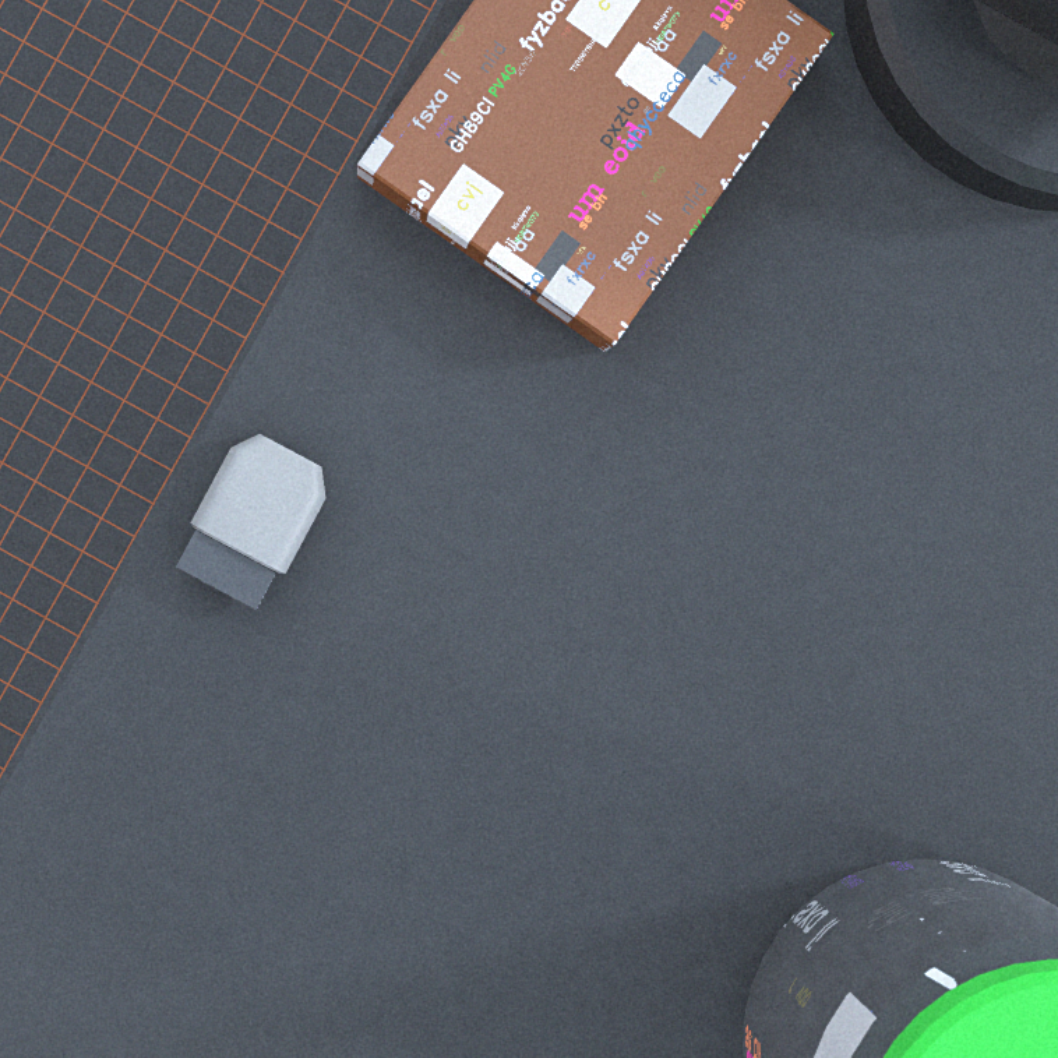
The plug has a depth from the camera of 24 inches.
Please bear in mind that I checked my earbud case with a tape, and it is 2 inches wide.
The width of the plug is 1 inch.
